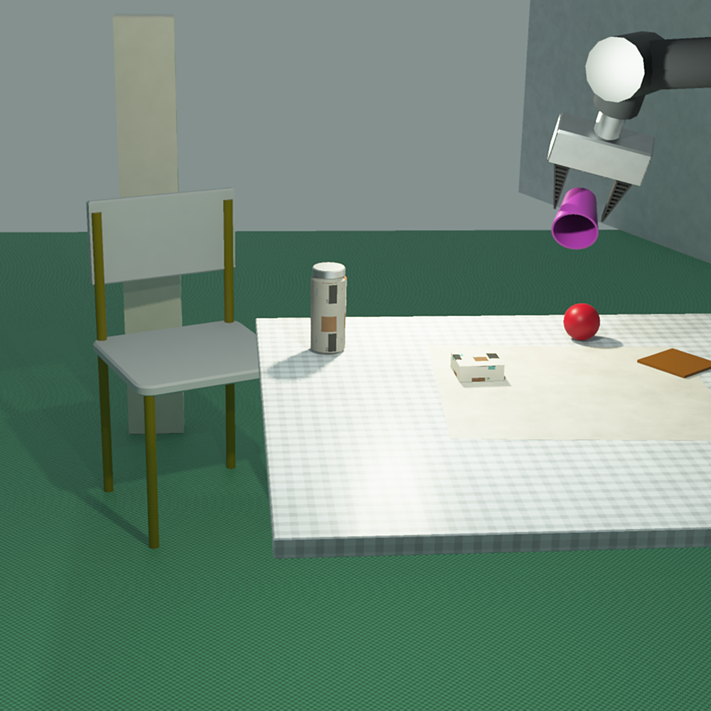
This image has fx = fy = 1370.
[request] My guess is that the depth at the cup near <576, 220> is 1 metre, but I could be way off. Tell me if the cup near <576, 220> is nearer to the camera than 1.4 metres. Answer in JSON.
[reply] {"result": false}
